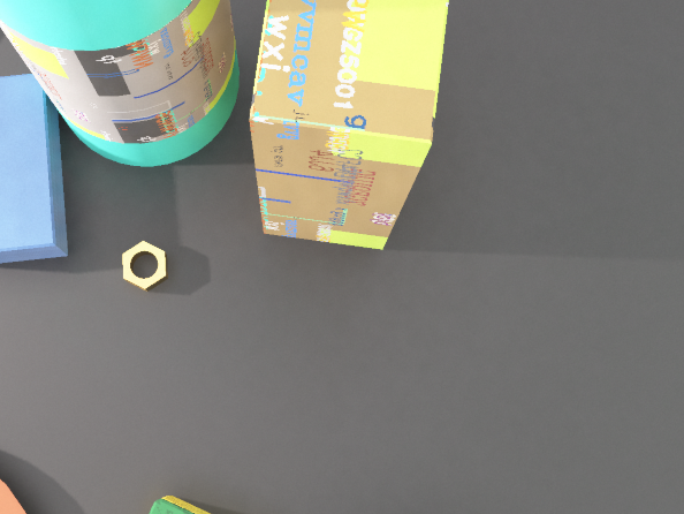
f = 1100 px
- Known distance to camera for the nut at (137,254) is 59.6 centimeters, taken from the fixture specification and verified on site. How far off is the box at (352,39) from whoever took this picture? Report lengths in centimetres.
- 40.1 centimeters from the camera.
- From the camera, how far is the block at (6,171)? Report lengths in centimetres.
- It's 57.4 centimeters away.
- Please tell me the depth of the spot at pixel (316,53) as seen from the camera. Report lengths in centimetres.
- It's 40 centimeters away.
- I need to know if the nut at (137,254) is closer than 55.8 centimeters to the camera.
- No.
